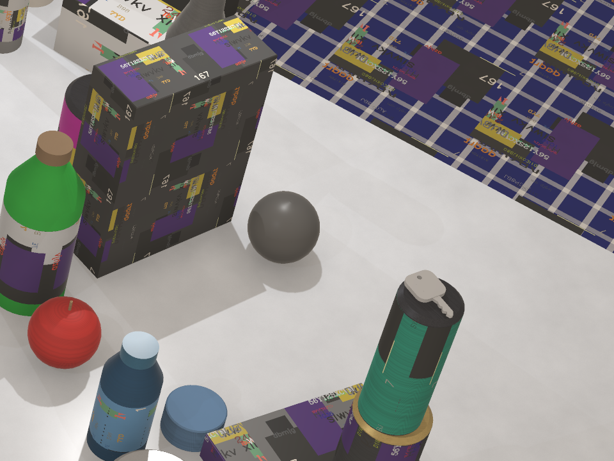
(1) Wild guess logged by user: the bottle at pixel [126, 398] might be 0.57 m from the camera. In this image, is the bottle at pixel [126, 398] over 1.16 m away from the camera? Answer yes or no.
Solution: yes
